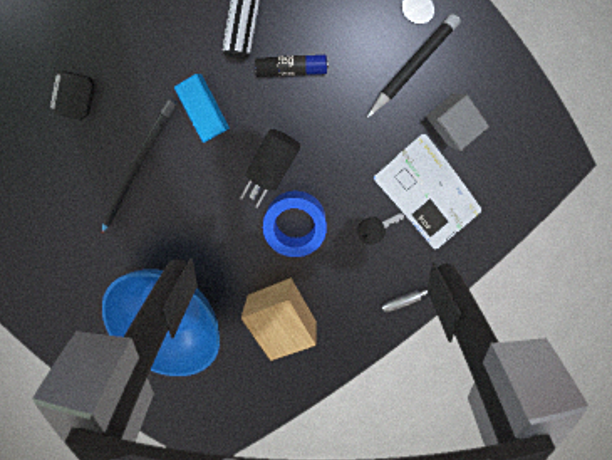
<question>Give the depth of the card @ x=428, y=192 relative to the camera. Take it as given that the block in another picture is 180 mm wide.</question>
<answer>277 mm.</answer>
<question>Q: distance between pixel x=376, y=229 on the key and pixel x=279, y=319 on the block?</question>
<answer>107 mm.</answer>
